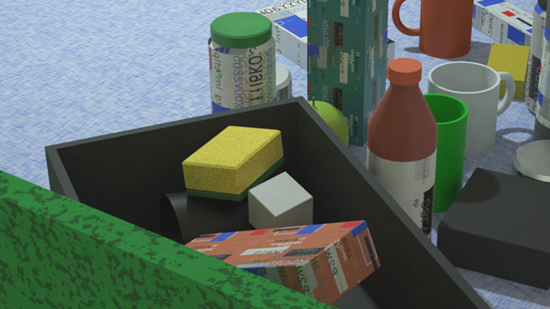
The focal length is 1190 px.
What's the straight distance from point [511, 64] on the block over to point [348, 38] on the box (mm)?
275 mm.

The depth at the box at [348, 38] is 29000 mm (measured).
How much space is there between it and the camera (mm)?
Roughly 1272 mm. The 29000 mm figure must have the wrong number or unit.

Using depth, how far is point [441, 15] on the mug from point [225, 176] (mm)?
542 mm.

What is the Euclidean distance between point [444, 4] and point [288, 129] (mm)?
395 mm.

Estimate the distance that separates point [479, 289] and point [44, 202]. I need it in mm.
575 mm.

